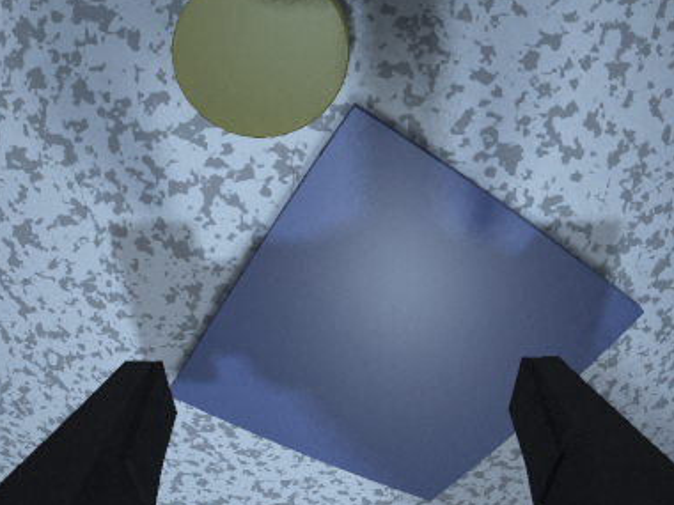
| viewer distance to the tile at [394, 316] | 138 mm |
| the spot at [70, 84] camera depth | 111 mm |
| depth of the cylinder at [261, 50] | 90 mm |
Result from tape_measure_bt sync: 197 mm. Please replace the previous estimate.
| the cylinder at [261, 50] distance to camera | 197 mm |
